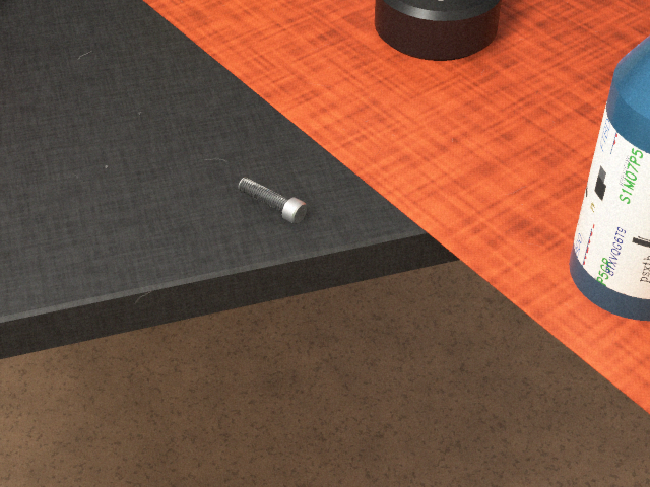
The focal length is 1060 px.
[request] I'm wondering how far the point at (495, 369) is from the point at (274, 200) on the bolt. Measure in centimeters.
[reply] 96.7
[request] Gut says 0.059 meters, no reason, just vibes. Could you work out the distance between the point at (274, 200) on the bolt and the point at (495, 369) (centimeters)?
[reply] 96.7
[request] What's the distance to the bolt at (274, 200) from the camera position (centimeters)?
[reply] 54.7
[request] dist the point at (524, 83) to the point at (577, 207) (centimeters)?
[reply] 11
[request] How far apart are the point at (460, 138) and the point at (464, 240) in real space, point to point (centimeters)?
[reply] 8.3
